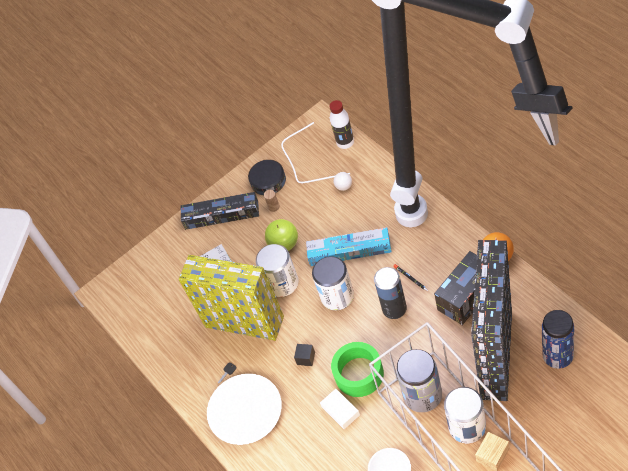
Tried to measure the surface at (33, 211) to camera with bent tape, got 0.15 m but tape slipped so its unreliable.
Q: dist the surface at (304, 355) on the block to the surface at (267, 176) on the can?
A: It comes to 0.48 m.
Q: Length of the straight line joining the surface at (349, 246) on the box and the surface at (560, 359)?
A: Around 0.53 m, point to point.
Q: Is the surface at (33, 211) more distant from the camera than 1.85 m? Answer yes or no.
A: Yes.
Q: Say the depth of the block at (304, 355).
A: Somewhere near 2.29 m.
